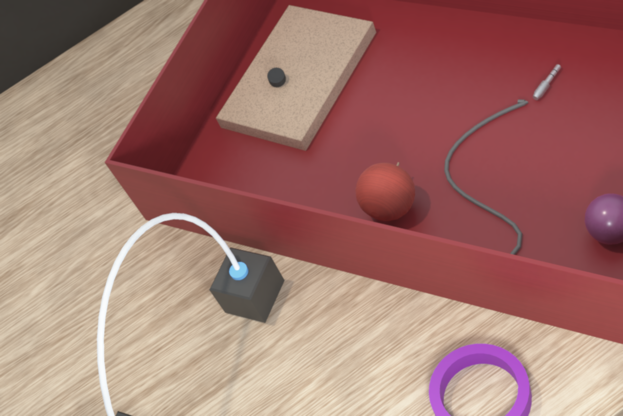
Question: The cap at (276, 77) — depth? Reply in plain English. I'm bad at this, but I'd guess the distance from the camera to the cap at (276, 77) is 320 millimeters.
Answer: Along the camera's viewing axis, the cap at (276, 77) is 1310 millimeters out.

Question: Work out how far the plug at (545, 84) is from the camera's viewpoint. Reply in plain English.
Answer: The plug at (545, 84) is at a depth of 1224 millimeters.

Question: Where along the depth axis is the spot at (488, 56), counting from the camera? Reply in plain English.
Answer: Seen from the camera, the spot at (488, 56) lies at a depth of 1283 millimeters.

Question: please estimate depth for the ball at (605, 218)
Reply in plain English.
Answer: The distance between the lens and the ball at (605, 218) is 1060 millimeters.

